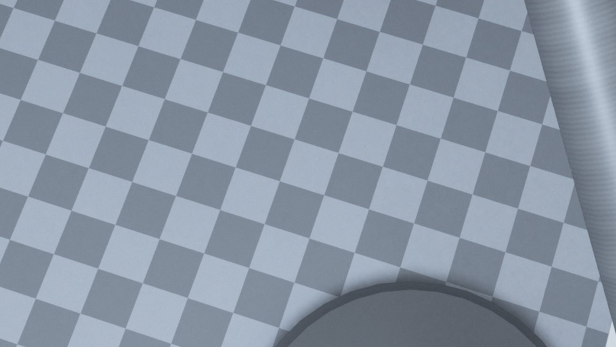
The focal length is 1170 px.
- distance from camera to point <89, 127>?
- 56.1 centimetres
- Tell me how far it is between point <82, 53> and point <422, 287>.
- 20.1 centimetres
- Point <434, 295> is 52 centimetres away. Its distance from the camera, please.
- 52 centimetres
